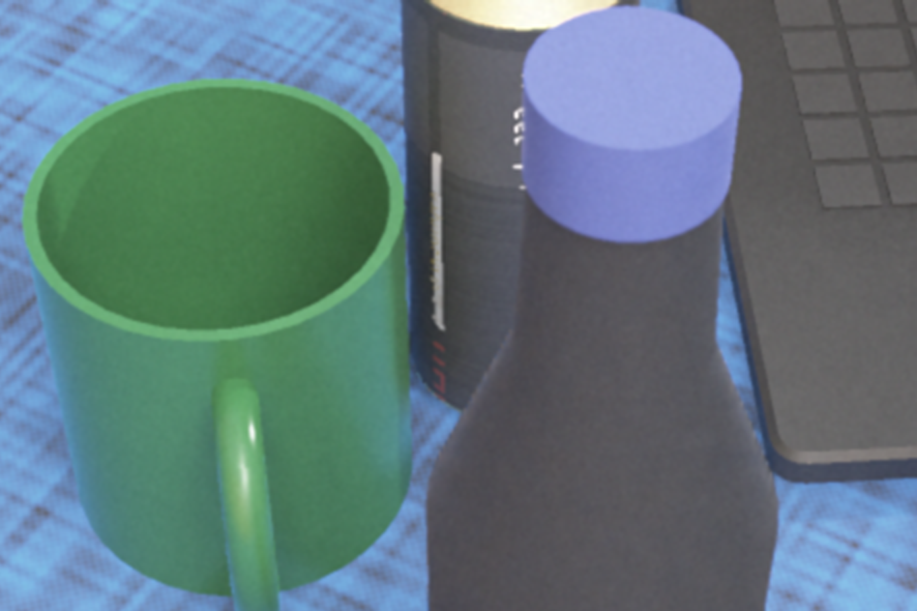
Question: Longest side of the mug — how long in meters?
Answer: Roughly 0.12 m at its longest.

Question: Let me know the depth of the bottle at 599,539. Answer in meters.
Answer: It's roughly 0.356 m from the lens.

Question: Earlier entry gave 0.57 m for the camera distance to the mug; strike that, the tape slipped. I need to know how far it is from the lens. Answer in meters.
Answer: 0.564 m, roughly.

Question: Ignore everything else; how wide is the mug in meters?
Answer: Somewhere near 0.08 m.

